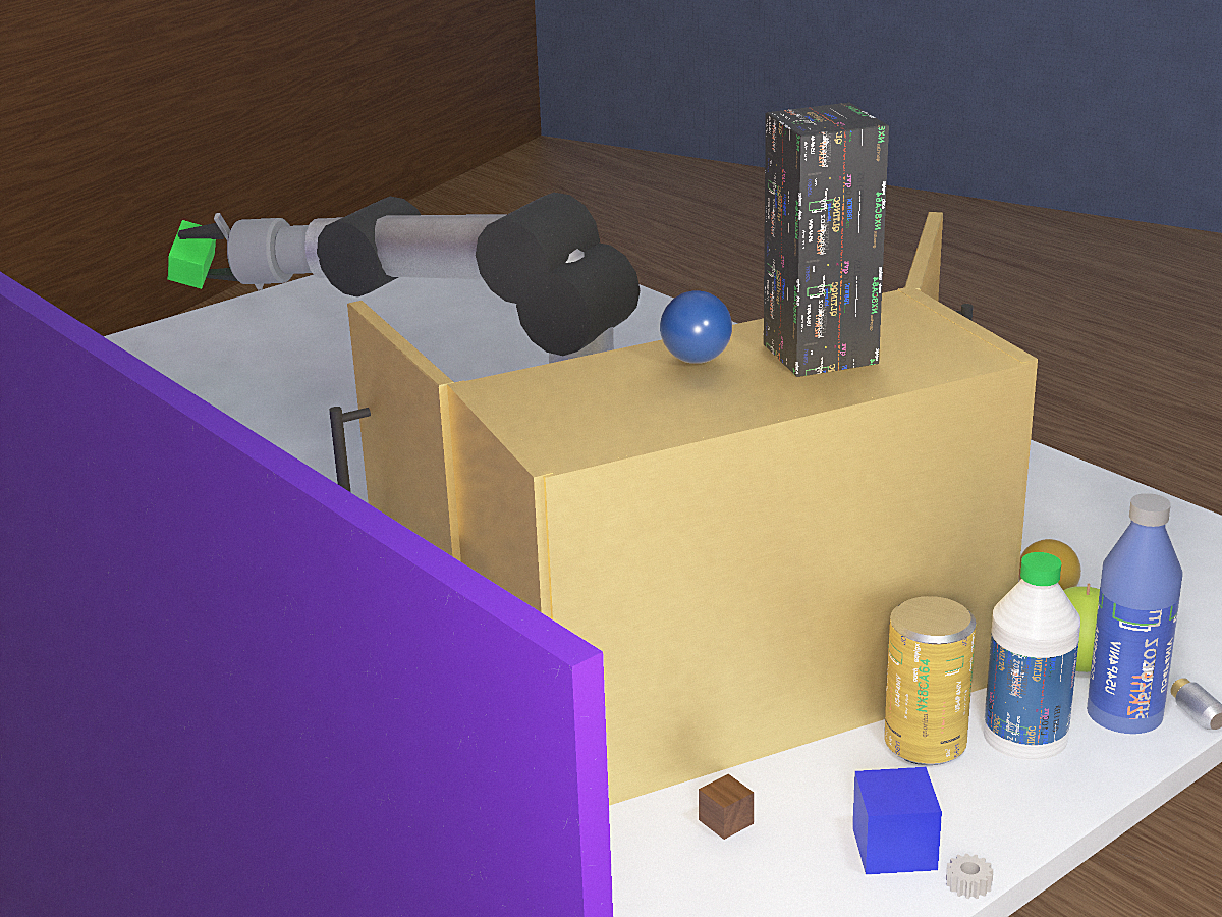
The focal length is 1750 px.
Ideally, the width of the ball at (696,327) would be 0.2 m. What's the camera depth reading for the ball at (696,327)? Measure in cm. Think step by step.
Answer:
Physical size ≈ 5.5 cm
Edge pixels: (670, 352), (721, 301)
Size in pixels = √((721 − 670)² + (352 − 301)²) = 72 px
Depth = focal length × physical size ÷ size in pixels = 1750 × 5.5 ÷ 72 = 133.7 cm
